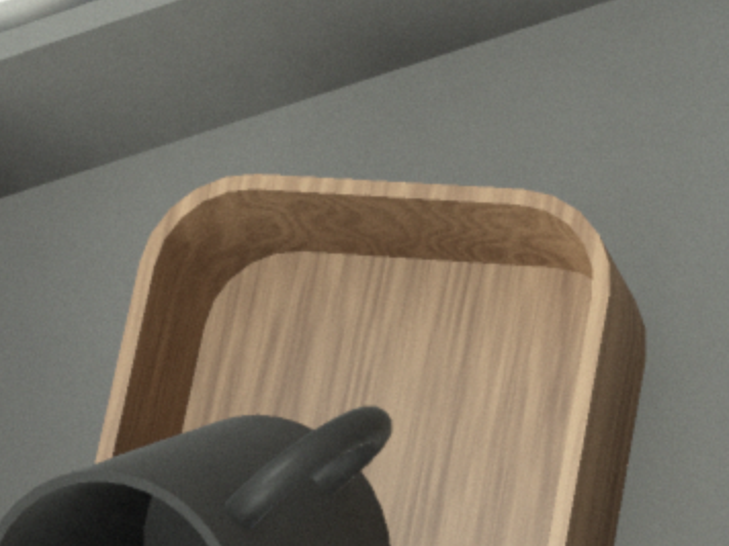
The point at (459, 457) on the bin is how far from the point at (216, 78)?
Straight line: 173 mm.
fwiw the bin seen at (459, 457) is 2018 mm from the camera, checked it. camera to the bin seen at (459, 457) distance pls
It's 2018 mm away.
